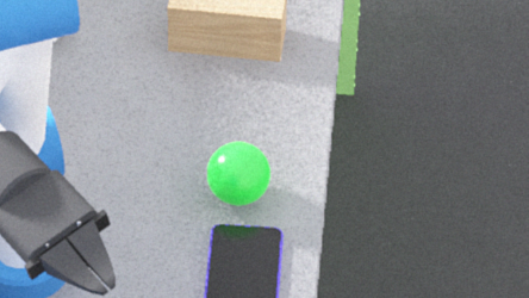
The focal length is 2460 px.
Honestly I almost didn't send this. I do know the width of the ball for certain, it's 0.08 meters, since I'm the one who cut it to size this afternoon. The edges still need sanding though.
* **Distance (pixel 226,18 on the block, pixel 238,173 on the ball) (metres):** 0.29
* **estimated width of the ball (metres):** 0.08
